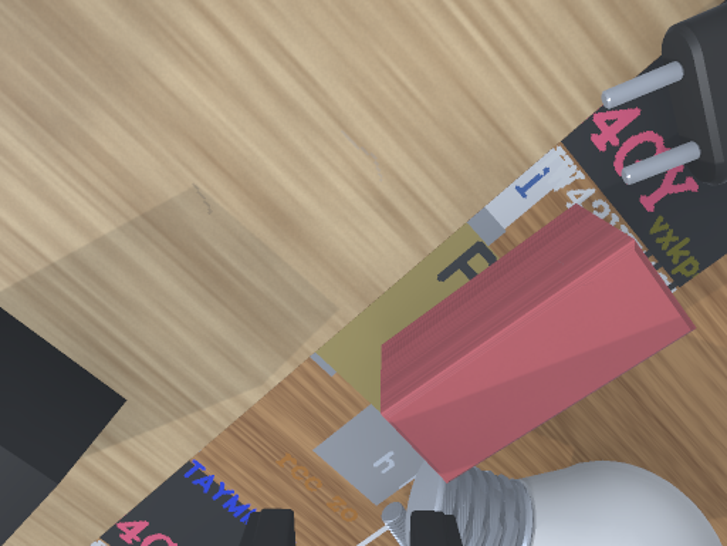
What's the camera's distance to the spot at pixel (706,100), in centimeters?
11.3 centimeters
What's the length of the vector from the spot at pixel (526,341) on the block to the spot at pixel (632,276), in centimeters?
2.5 centimeters
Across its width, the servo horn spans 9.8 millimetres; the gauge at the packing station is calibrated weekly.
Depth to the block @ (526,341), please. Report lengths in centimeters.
11.1 centimeters
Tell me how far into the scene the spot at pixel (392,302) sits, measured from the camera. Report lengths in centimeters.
14.8 centimeters
